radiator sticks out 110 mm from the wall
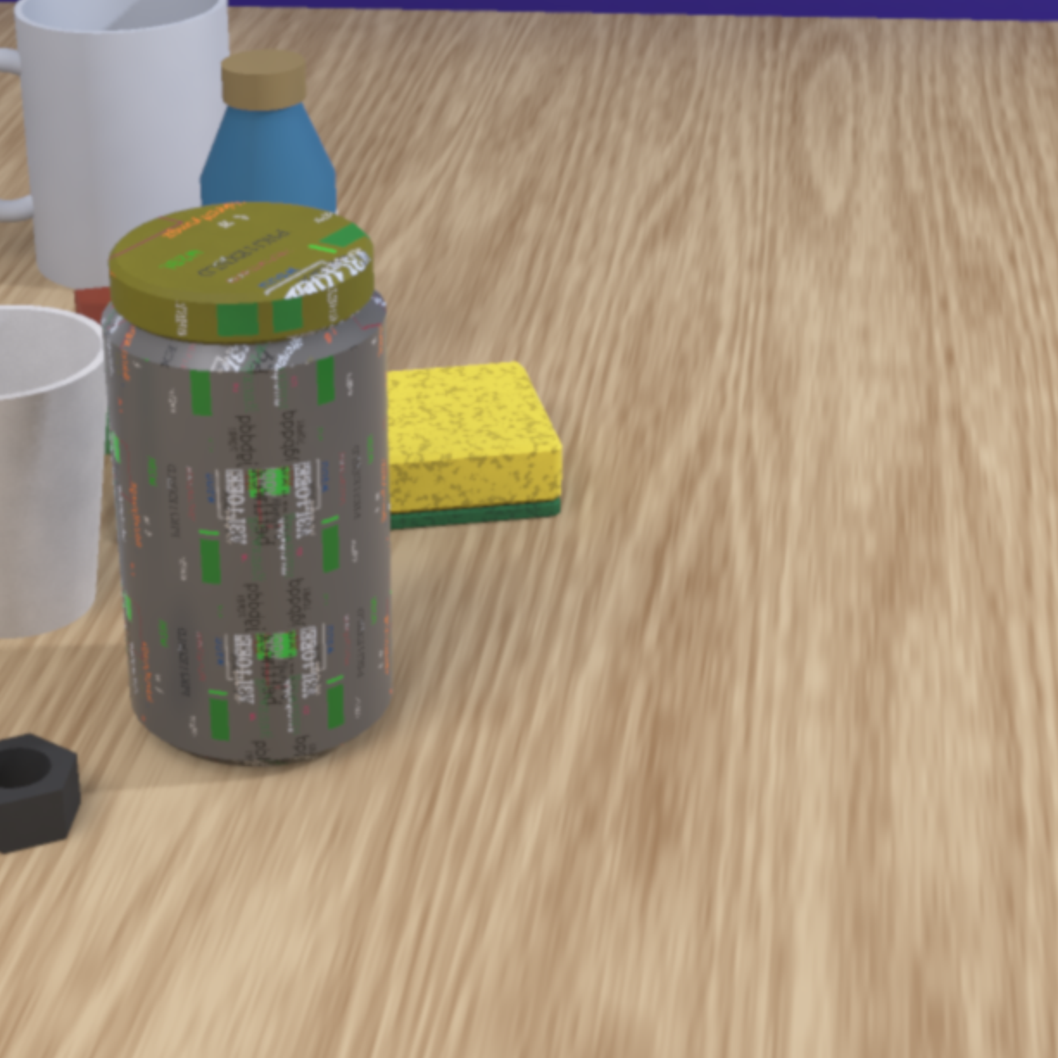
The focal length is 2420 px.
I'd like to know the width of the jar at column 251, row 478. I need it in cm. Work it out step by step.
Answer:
Distance ≈ 68.2 cm
Opposite edges: (115, 487), (389, 480)
Size in the image = √((389 − 115)² + (487 − 480)²) = 274 px
Actual size = distance × size in the image ÷ focal length = 68.2 × 274 ÷ 2420 = 7.7 cm
